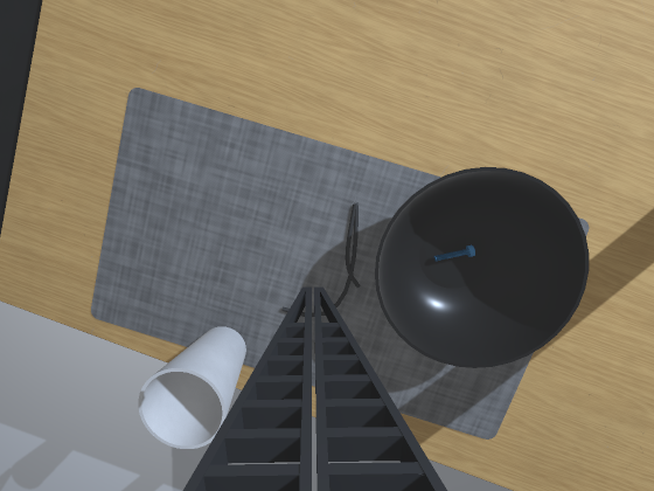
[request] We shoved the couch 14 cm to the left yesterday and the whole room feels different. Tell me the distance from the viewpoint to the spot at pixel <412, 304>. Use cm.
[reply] 35 cm
